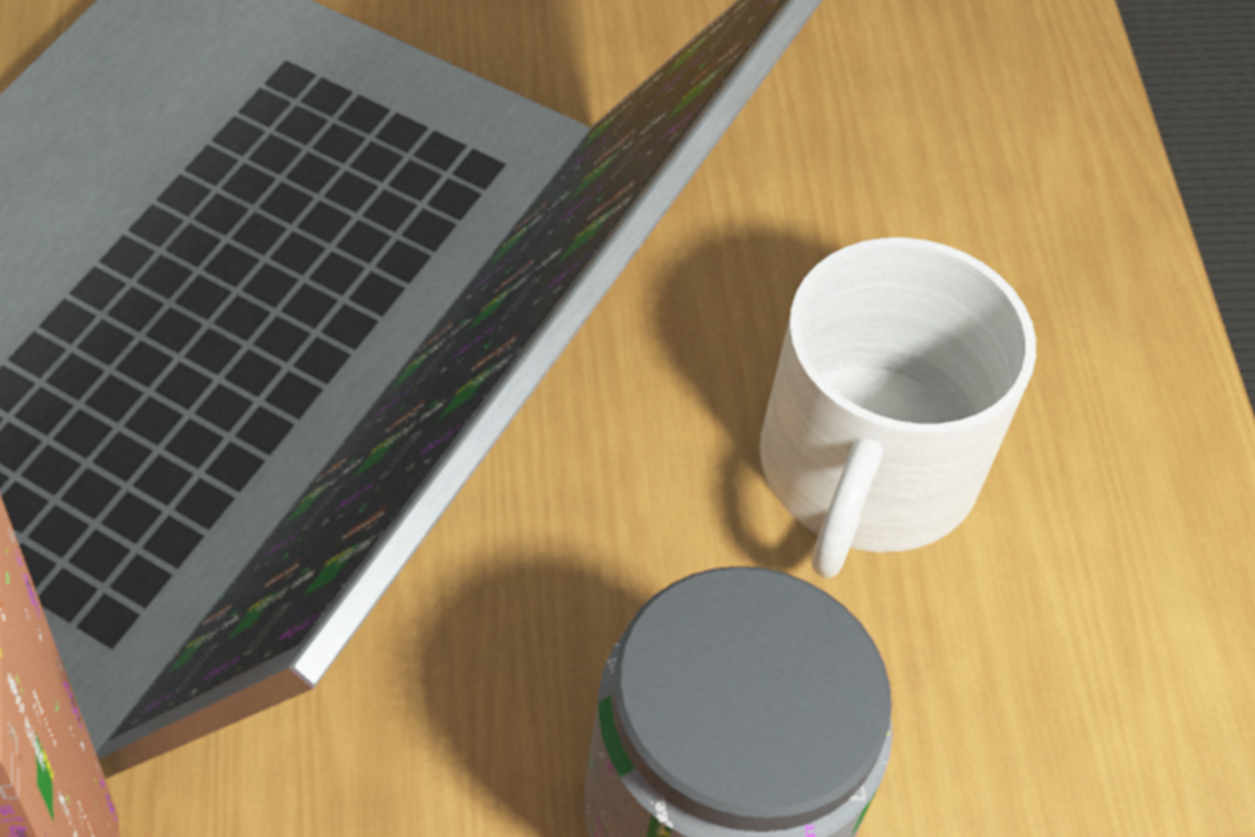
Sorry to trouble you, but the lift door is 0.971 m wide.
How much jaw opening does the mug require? Approx. 0.077 m
